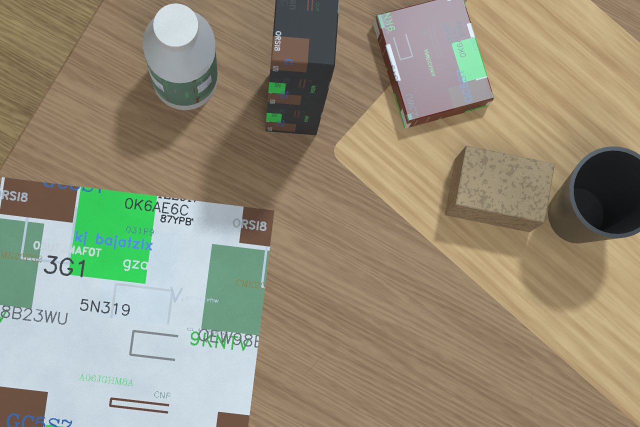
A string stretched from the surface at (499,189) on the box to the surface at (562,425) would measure 19 centimeters.
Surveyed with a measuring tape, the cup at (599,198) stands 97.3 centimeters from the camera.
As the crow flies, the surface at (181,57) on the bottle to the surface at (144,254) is 16.8 centimeters.
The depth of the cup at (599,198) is 97.3 centimeters.
